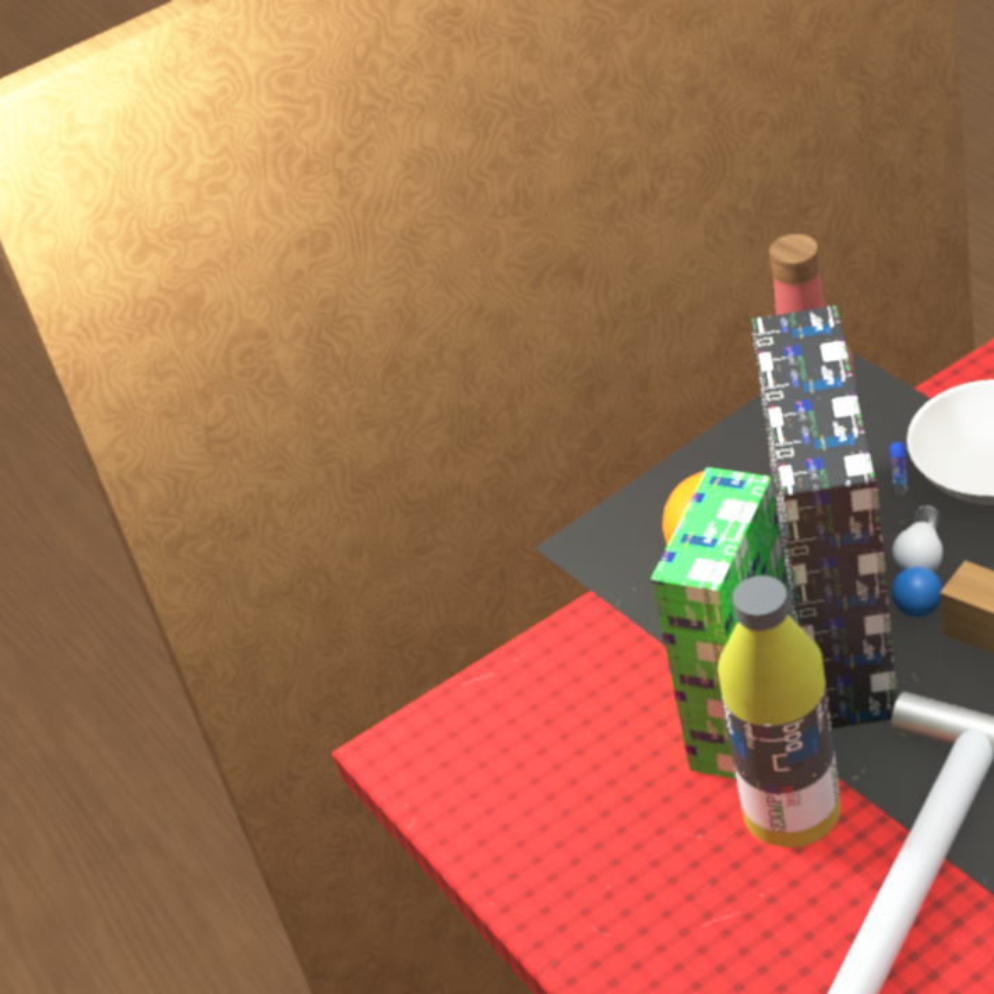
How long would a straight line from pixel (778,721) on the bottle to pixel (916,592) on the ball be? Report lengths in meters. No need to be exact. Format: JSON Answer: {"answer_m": 0.2}
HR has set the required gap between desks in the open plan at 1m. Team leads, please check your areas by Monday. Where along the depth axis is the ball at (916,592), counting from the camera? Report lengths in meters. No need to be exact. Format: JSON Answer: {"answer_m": 1.5}
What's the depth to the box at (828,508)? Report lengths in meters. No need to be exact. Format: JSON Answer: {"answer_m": 1.3}
